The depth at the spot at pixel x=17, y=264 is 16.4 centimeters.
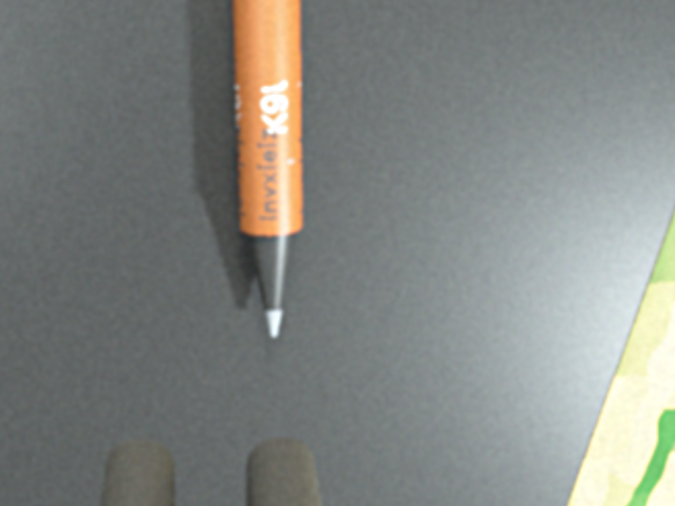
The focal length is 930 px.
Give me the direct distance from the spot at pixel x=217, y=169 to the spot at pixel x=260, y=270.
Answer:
2 centimeters
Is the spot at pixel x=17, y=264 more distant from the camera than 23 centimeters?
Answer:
no
